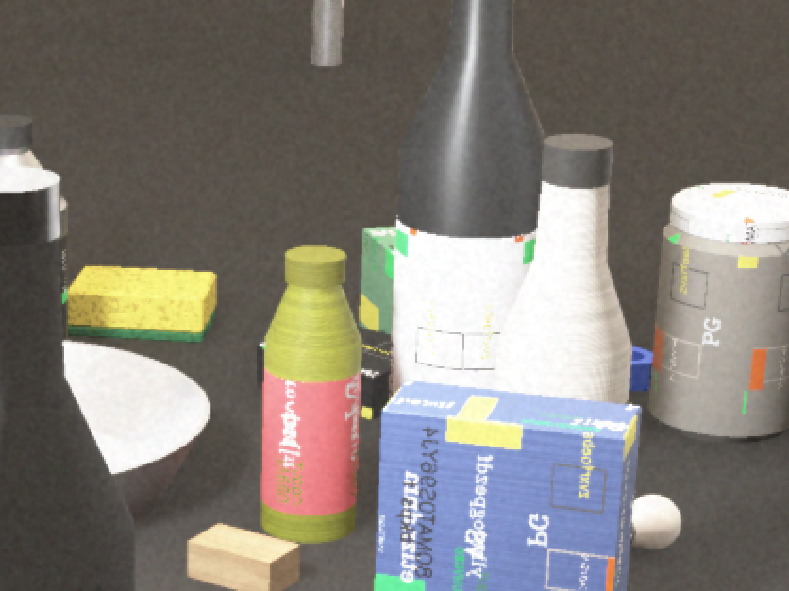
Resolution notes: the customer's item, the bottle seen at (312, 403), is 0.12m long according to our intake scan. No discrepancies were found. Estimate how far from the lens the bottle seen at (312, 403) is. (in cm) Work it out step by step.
Real size: about 12.0 cm, as given
Edges: (307, 541), (315, 247)
Size in pixels = sqrt((315 - 307)^2 + (541 - 247)^2) = 294 px
Focal length: about 2480 px
Distance from the camera = focal length * real size / size in pixels = 2480 * 12.0 / 294 = 101.2 cm
